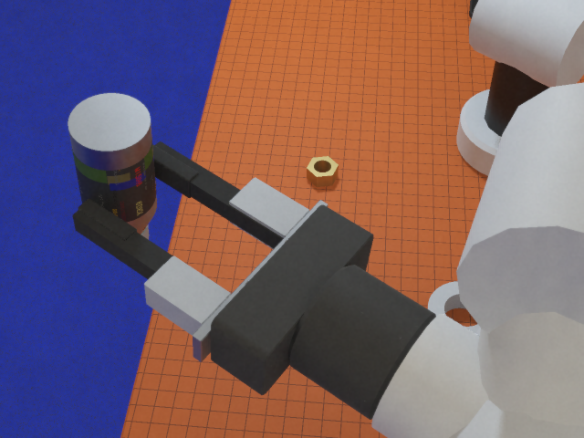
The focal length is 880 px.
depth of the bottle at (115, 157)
457mm from the camera.
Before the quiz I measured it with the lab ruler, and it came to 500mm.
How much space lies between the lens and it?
Based on your figure, 500mm.
